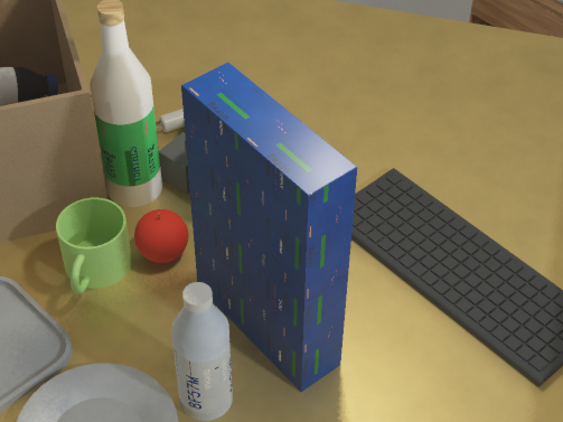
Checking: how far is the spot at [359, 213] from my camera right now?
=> About 1394 mm
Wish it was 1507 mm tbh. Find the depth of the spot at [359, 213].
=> About 1394 mm
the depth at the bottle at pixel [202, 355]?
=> About 1101 mm
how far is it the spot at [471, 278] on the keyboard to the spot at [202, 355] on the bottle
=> About 394 mm
